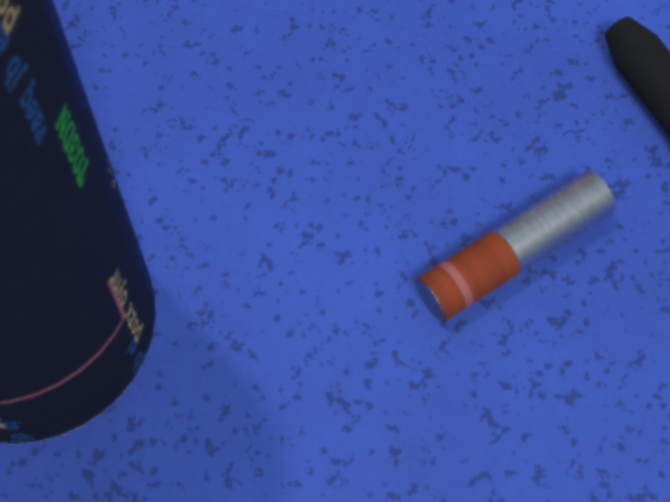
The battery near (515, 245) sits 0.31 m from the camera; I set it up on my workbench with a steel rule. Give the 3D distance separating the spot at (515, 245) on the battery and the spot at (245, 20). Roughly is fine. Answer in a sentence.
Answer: I get 0.1 m.
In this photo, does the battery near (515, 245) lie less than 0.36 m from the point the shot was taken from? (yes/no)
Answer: yes
